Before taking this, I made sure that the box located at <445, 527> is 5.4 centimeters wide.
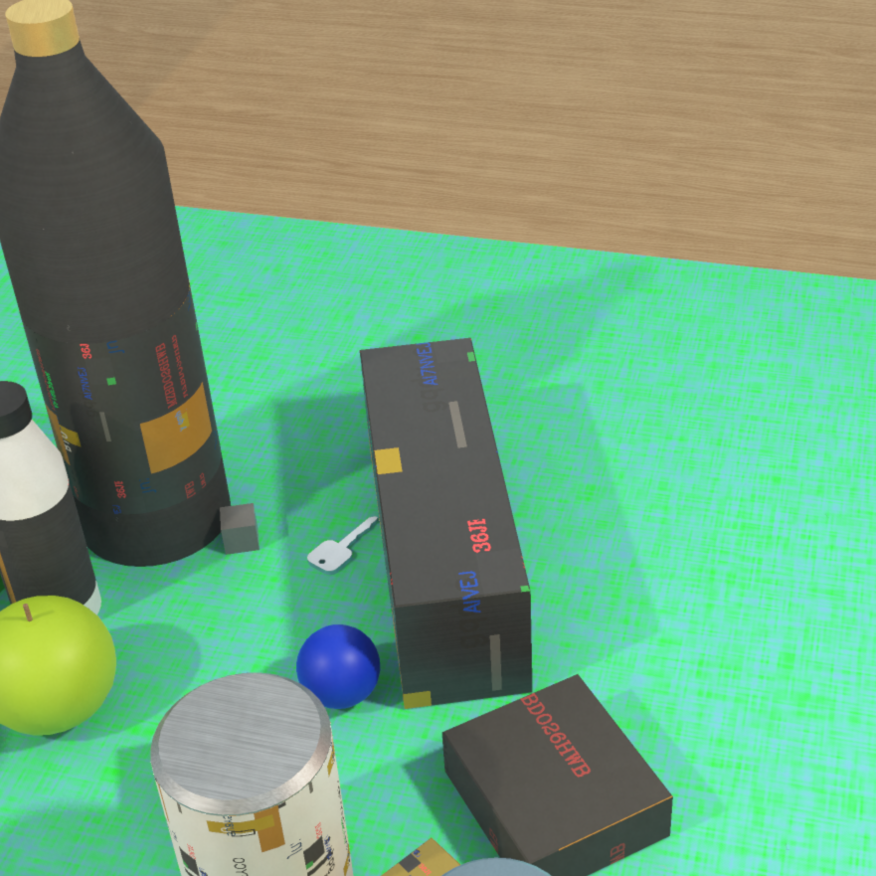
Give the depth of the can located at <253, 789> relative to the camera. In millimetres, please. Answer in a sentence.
The can located at <253, 789> is at a depth of 485 mm.

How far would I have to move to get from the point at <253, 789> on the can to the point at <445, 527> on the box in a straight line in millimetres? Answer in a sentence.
A straight line from the point at <253, 789> on the can to the point at <445, 527> on the box would be 166 mm long.

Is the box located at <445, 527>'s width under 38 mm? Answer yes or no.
no

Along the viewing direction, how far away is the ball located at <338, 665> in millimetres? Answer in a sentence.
The ball located at <338, 665> is at a depth of 605 mm.

